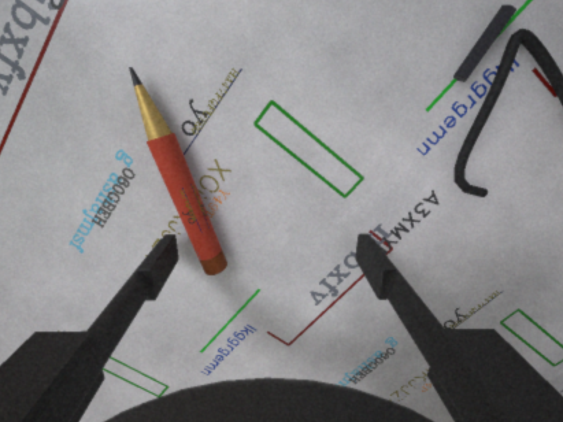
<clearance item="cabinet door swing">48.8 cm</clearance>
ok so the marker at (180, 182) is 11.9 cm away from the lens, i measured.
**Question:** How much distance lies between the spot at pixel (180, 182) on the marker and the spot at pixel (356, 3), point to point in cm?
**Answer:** Approximately 10.4 cm

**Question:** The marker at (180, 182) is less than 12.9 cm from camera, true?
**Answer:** Yes

